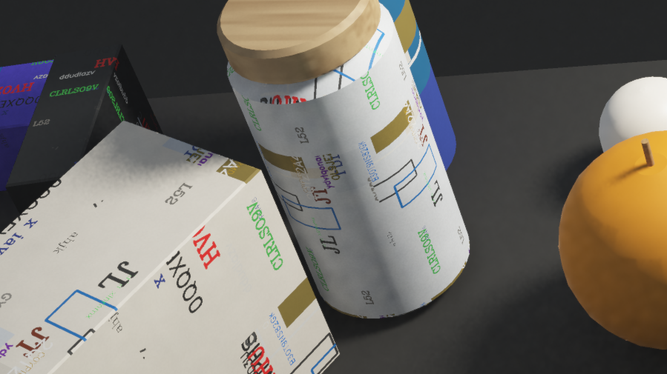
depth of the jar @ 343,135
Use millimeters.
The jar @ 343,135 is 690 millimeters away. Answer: 690 millimeters
